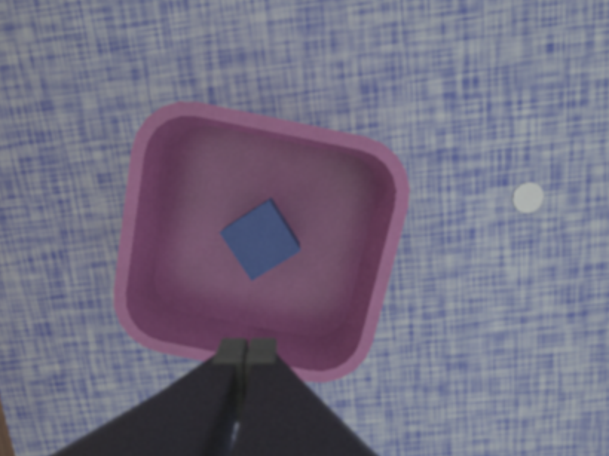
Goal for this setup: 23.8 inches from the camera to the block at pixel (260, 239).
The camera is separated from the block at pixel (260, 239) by 10.9 inches.
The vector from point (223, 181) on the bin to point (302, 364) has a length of 5.3 inches.
